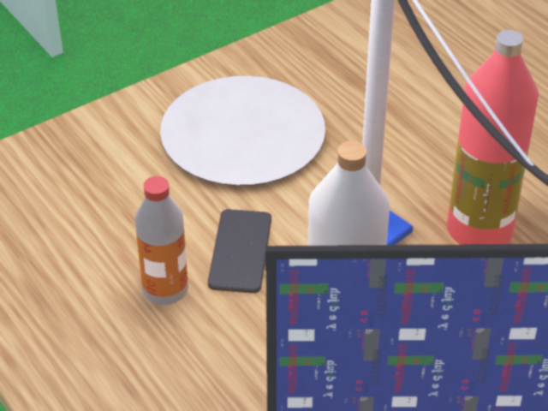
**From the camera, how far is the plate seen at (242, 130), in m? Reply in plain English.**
Approximately 1.84 meters.

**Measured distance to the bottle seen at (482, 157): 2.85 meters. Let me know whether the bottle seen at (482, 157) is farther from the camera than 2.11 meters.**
yep

